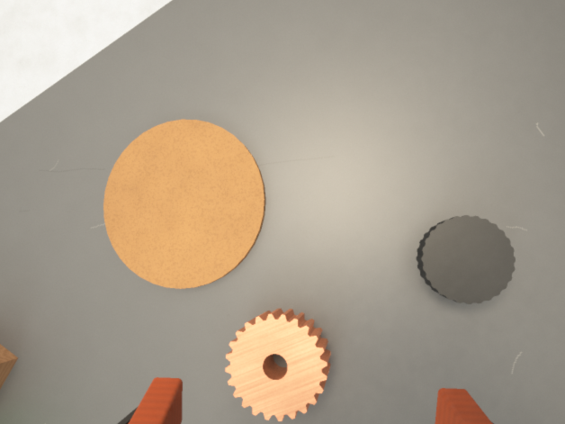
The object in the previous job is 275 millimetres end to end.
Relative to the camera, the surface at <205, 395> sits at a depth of 233 millimetres.
